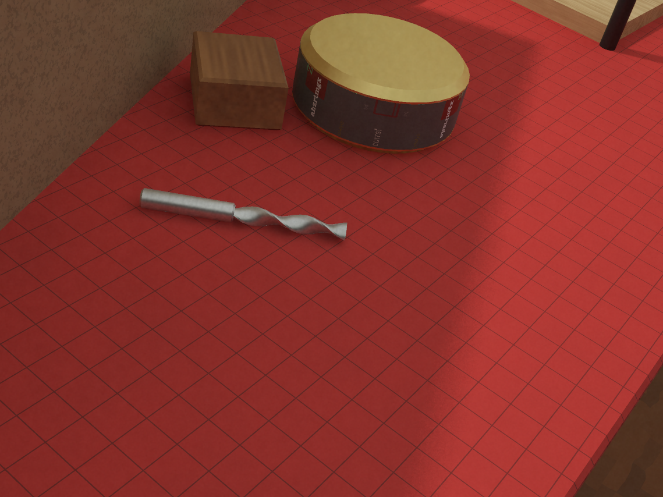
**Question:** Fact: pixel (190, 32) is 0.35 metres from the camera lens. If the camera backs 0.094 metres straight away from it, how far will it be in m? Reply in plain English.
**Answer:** Going by the figure you gave, it's 0.444 metres.

